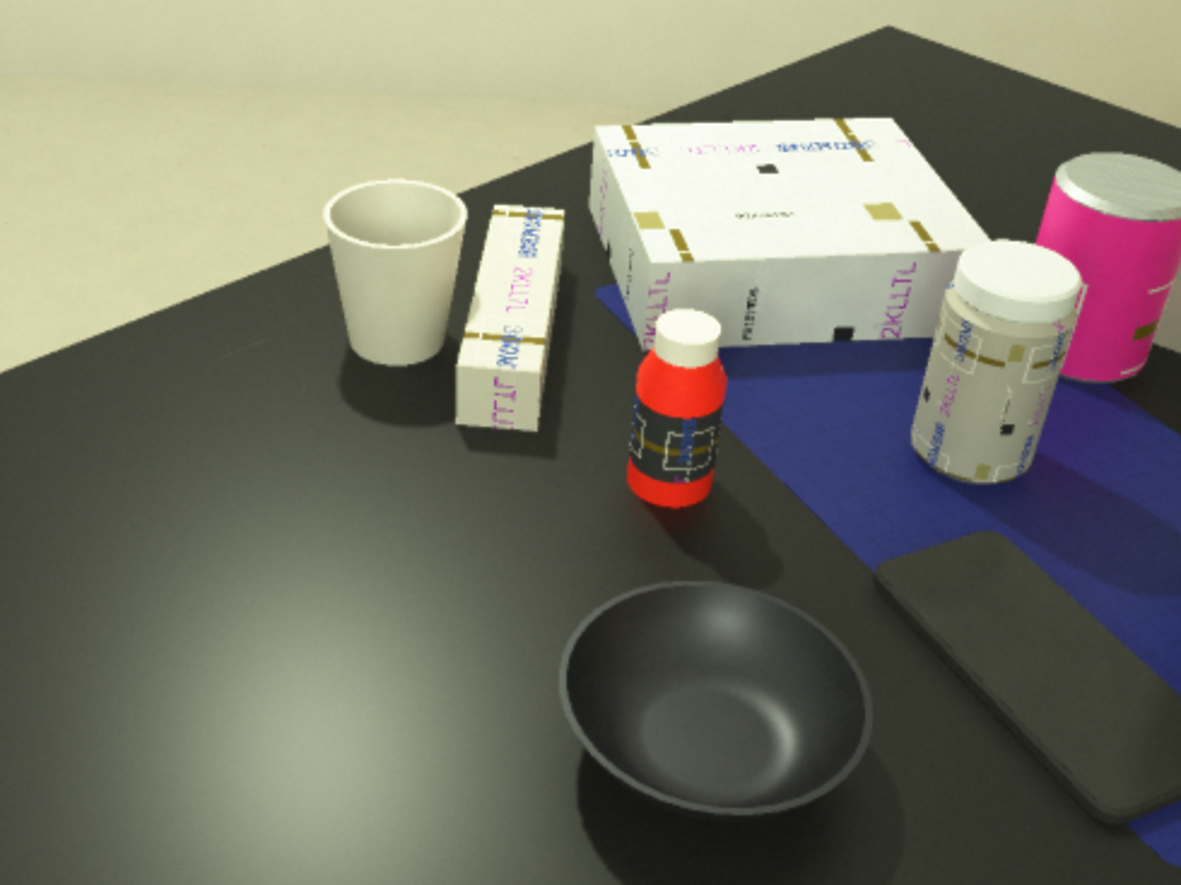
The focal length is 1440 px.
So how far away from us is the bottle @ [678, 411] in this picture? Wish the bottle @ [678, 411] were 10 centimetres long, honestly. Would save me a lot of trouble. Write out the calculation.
Physical span ≈ 9.8 cm
Edges: (664, 505), (691, 312)
Apparent span = √((691 - 664)² + (505 - 312)²) = 195 px
Depth = focal length · physical span / apparent span = 1440 · 9.8 / 195 = 72.4 cm
